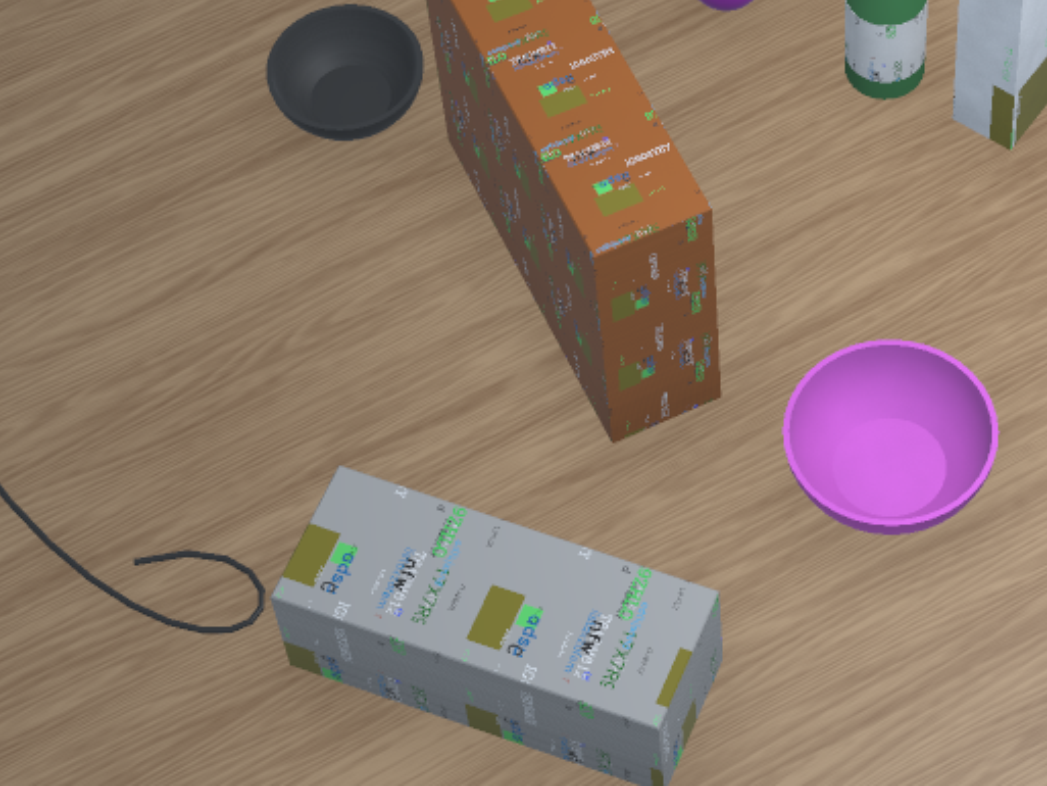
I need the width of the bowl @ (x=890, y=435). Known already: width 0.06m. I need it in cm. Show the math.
Real span = 6.0 cm (as stated)
So the width is 6.0 cm.
